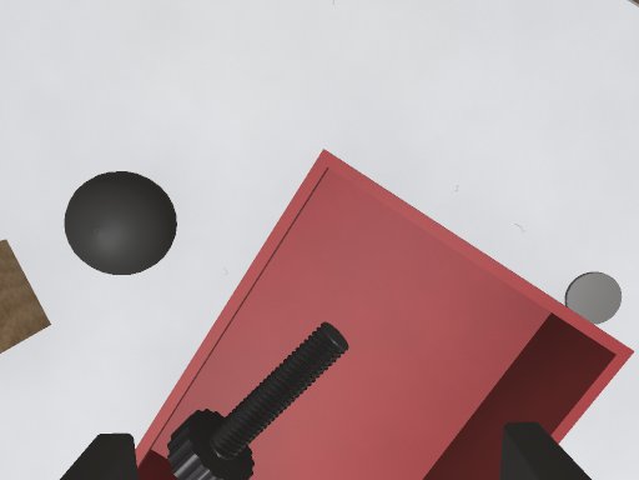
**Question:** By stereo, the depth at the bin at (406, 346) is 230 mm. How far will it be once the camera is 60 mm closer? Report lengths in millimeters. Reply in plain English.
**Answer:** Going by the figure you gave, it's 170 mm.

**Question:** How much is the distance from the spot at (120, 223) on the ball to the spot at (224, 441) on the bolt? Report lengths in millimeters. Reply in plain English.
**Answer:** Straight line: 107 mm.

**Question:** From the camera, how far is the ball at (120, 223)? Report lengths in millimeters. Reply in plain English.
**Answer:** 185 mm.

